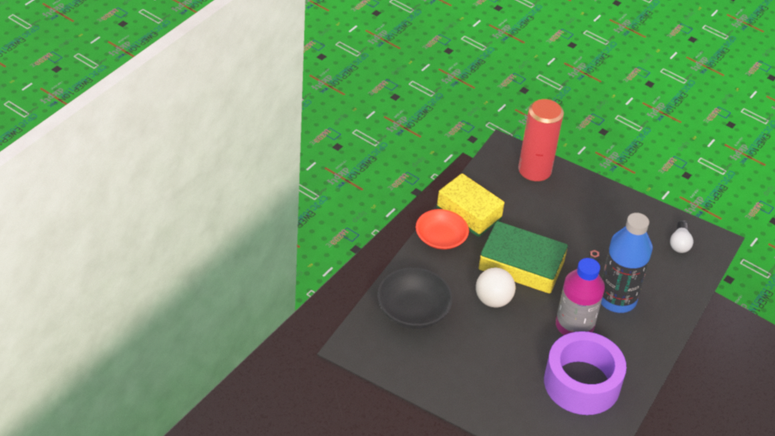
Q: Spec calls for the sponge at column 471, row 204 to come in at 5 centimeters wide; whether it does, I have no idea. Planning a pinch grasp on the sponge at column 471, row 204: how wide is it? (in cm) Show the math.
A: Distance from the camera ≈ 222.9 cm
Endpoints: (461, 217), (482, 187)
Apparent size = √((482 - 461)² + (217 - 187)²) = 37 px
Focal length ≈ 1470 px
True size = distance from the camera × apparent size / focal length = 222.9 × 37 / 1470 = 5.6 cm
